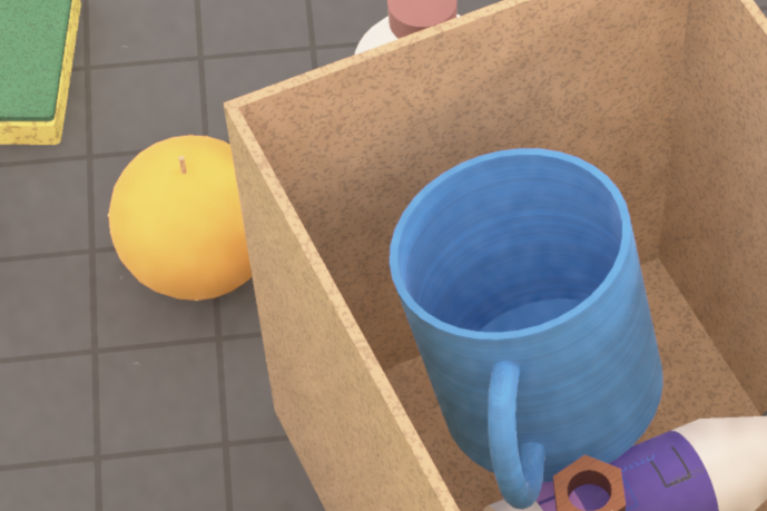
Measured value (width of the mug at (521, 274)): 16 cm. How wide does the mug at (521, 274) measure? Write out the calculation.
Real size ~ 16.0 cm (your figure)
So the width is 16.0 cm.
